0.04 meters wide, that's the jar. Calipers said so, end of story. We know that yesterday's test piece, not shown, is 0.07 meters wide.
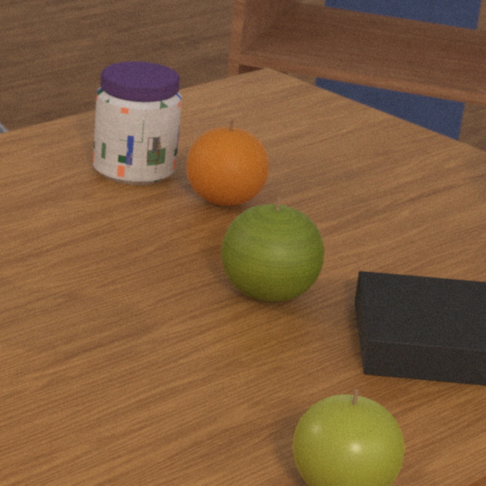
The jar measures 0.04 meters across.
